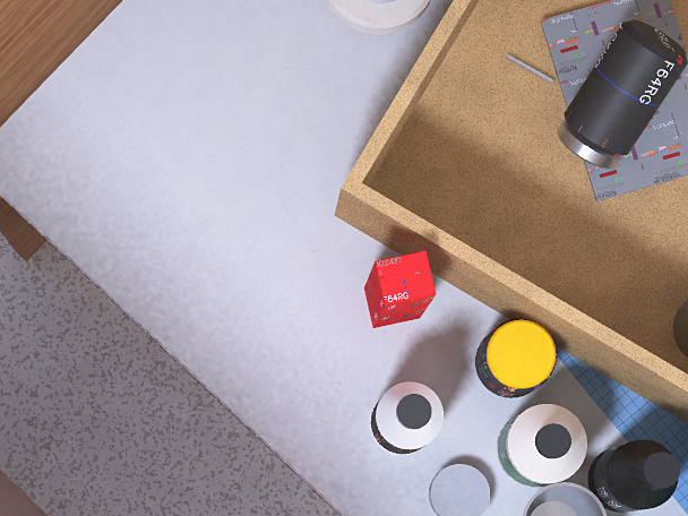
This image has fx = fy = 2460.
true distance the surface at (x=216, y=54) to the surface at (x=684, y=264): 0.48 m
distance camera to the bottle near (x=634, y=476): 2.1 m
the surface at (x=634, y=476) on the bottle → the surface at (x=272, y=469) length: 0.94 m
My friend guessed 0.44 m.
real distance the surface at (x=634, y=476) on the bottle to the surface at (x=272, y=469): 0.94 m
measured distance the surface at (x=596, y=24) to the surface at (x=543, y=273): 0.24 m
